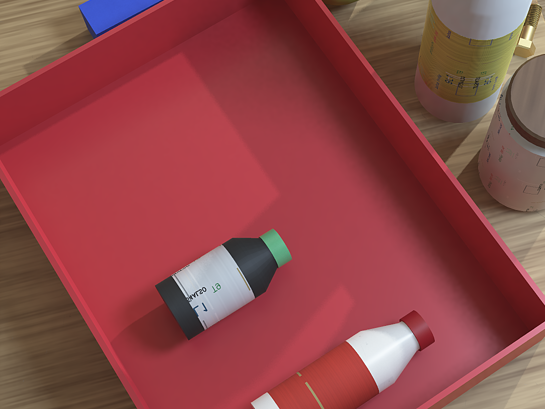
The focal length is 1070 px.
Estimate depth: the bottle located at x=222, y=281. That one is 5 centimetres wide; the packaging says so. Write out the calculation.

Actual span = 5.0 cm (given)
Edges: (210, 251), (244, 304)
Span in pixels = √((244 - 210)² + (304 - 251)²) = 63 px
Depth = focal length · actual span / span in pixels = 1070 · 5.0 / 63 = 84.9 cm
